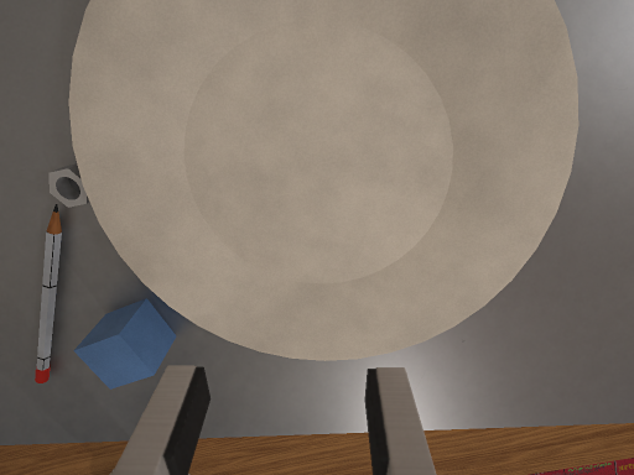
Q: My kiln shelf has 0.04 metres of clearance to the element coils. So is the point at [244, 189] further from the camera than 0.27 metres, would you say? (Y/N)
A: N
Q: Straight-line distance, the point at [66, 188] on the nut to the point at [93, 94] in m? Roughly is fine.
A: 0.06
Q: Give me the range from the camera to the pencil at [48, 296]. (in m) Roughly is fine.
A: 0.23
